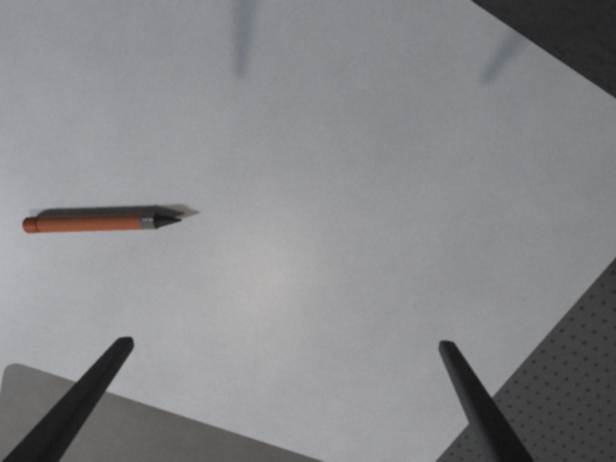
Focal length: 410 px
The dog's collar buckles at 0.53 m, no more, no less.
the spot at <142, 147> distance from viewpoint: 0.247 m
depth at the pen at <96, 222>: 0.253 m
